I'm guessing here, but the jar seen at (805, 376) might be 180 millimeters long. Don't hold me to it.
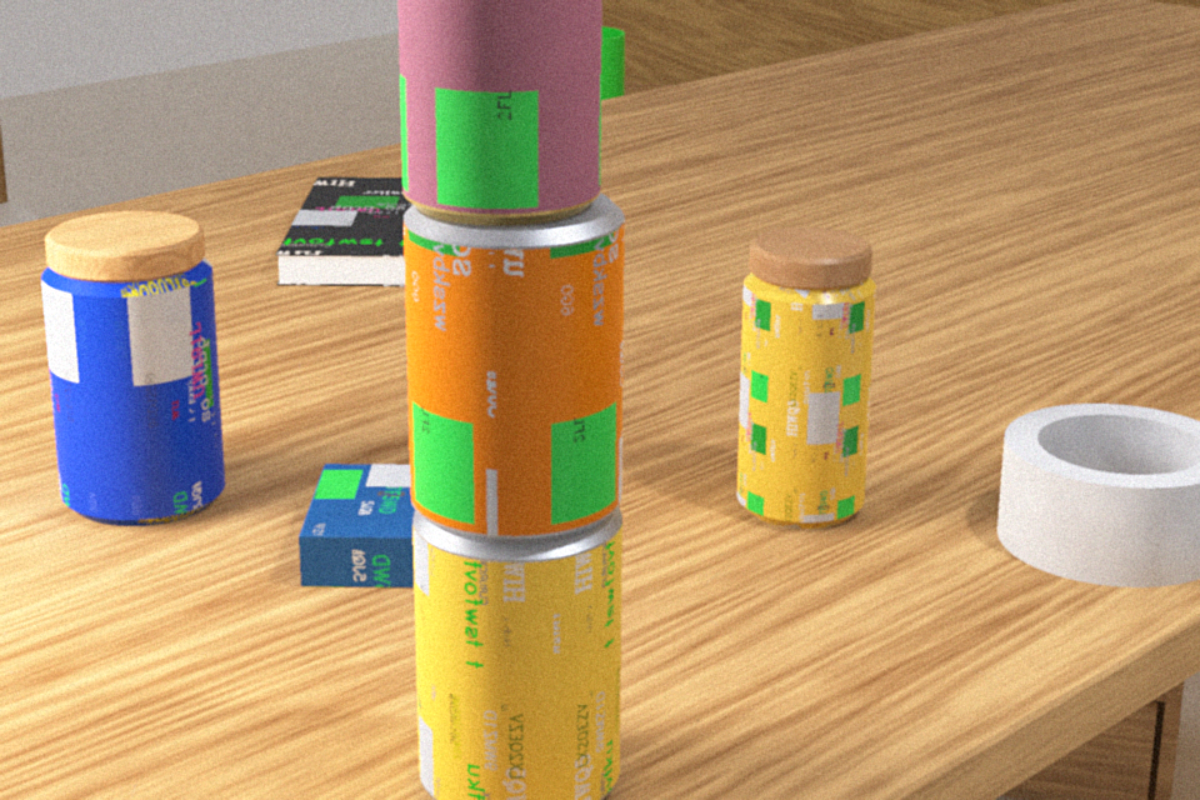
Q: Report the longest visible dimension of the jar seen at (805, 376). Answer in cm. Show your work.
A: Distance from the camera ~ 100.3 cm
Edge pixels: (797, 528), (813, 227)
Size in pixels = sqrt((813 - 797)**2 + (528 - 227)**2) = 301 px
Focal length ~ 2140 px
Real size = distance from the camera * size in pixels / focal length = 100.3 * 301 / 2140 = 14.1 cm
